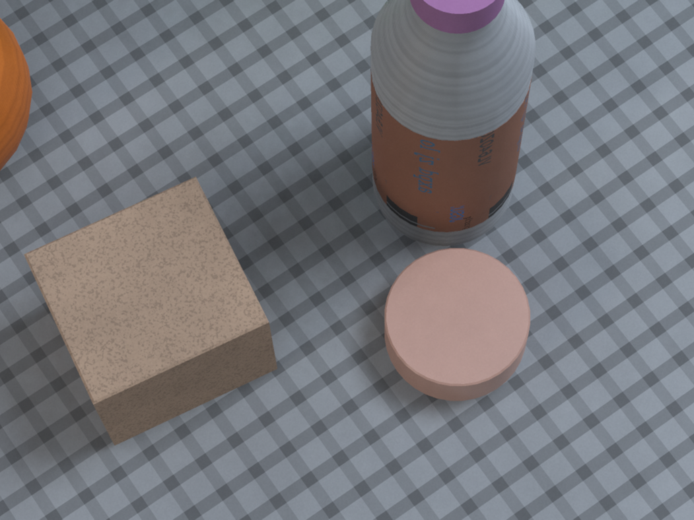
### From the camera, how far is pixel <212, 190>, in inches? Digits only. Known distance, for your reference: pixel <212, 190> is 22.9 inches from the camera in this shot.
22.9

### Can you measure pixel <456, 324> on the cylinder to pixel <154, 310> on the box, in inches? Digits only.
3.4

